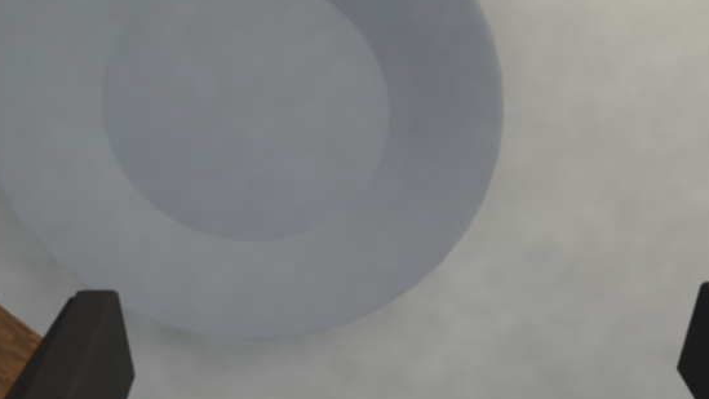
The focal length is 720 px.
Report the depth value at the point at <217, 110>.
~358mm

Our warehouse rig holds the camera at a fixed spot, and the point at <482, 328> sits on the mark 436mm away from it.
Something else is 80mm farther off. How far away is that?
516mm

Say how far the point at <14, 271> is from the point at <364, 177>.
~207mm

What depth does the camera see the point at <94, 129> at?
~358mm

